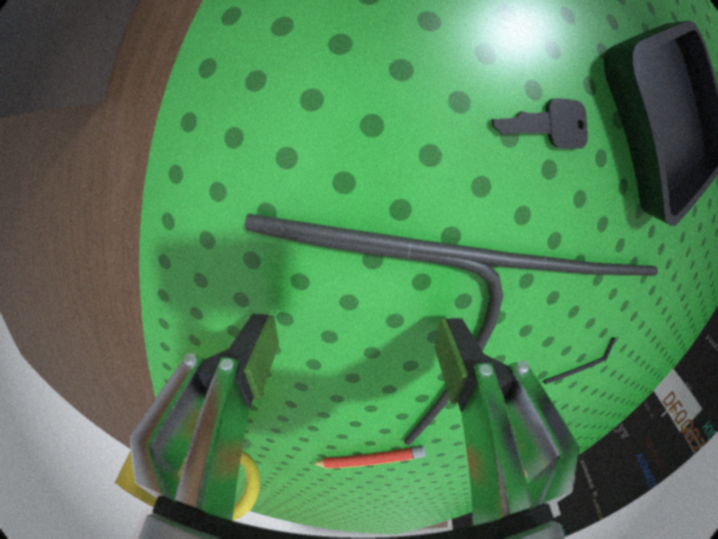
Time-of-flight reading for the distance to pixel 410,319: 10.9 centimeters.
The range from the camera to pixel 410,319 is 10.9 centimeters.
